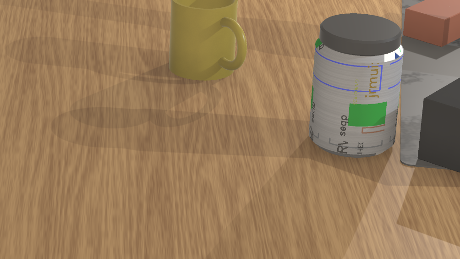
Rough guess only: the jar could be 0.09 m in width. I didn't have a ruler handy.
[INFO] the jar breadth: 0.08 m
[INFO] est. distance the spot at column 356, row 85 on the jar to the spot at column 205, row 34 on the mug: 0.23 m
